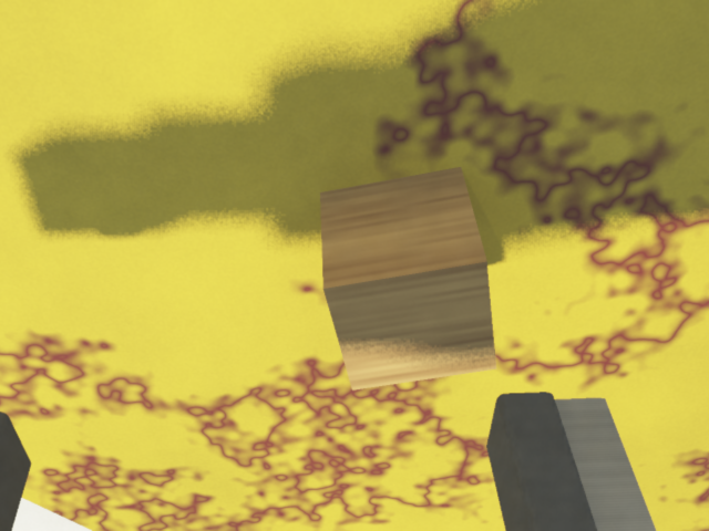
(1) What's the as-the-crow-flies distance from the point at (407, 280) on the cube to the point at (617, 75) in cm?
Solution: 5.3 cm
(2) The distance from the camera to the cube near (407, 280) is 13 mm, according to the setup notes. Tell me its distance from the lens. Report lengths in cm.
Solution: I think there's been a mix-up: it looks like 12.9 cm, not 13 mm.
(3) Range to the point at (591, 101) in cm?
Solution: 14 cm
